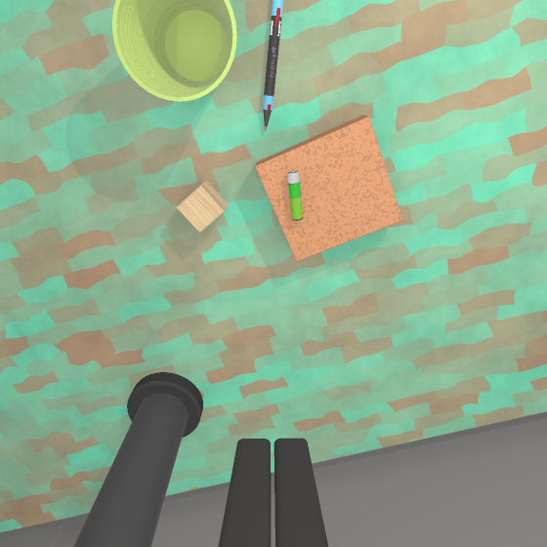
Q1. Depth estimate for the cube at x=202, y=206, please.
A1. 40.2 cm.

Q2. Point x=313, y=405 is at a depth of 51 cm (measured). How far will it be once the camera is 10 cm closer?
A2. 41 cm.

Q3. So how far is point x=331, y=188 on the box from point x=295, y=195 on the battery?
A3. 3.4 cm.

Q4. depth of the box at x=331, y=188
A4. 37.8 cm.

